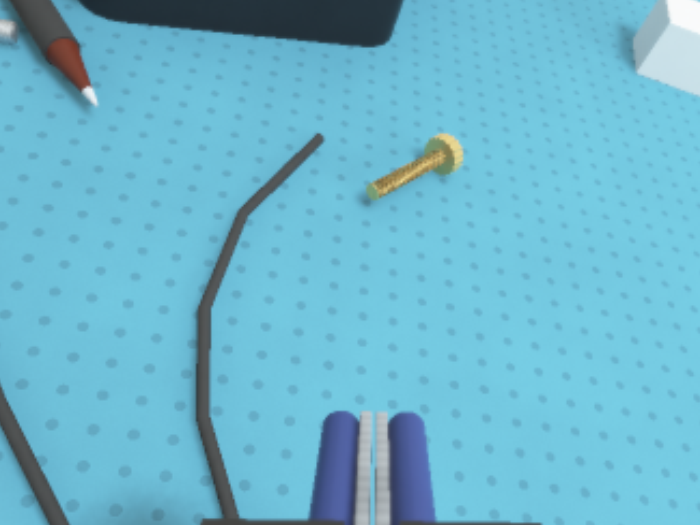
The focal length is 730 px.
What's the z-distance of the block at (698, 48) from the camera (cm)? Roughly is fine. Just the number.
33
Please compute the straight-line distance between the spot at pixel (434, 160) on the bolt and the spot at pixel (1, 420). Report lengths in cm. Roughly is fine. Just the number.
16
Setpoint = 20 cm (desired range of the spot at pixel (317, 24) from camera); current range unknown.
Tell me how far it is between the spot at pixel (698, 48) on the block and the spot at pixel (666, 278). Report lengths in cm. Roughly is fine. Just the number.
13
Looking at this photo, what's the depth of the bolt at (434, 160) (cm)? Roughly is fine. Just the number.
25
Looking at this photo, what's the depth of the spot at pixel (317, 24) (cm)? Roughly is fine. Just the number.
29
